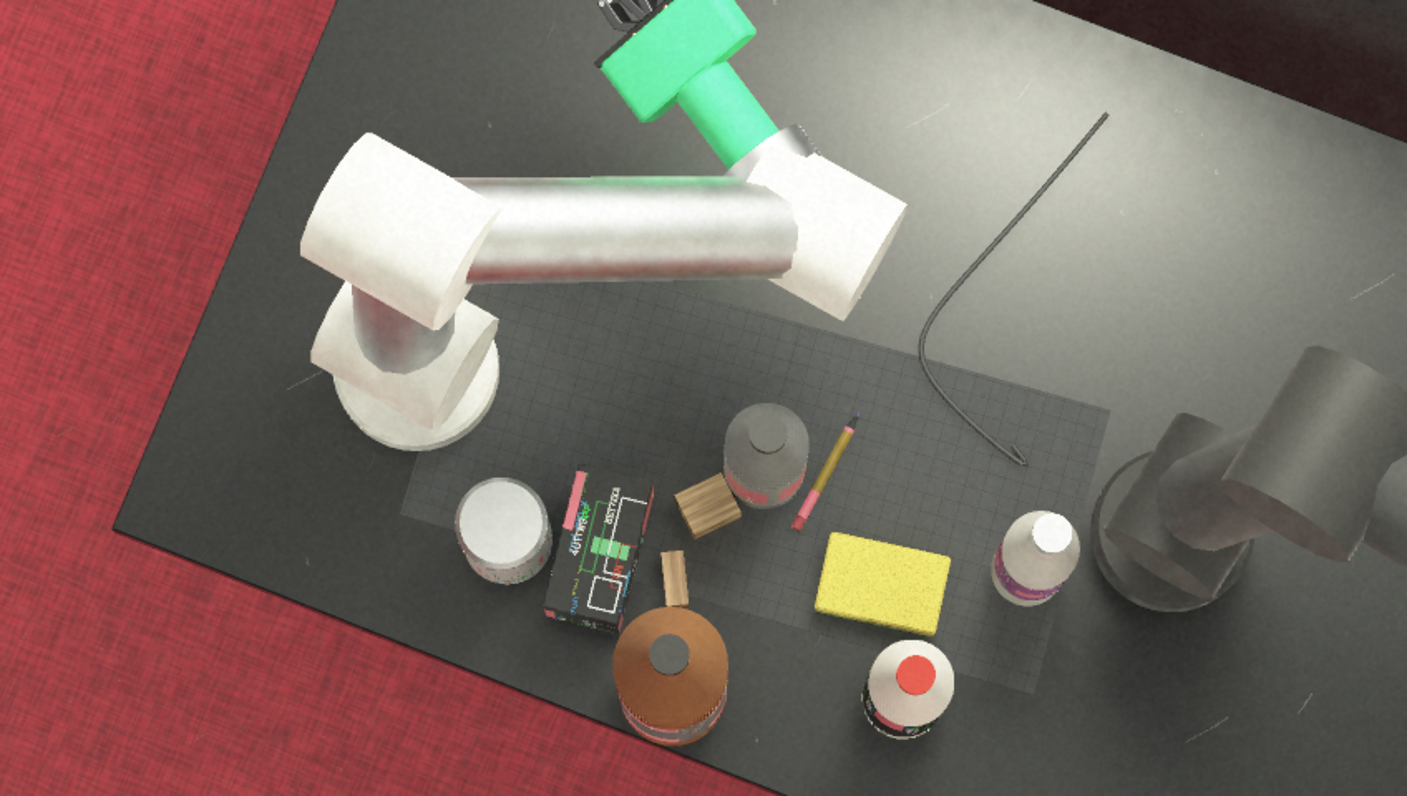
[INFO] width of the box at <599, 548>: 0.06 metres.
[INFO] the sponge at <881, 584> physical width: 0.07 metres.
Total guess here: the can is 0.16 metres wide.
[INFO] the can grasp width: 0.07 metres.
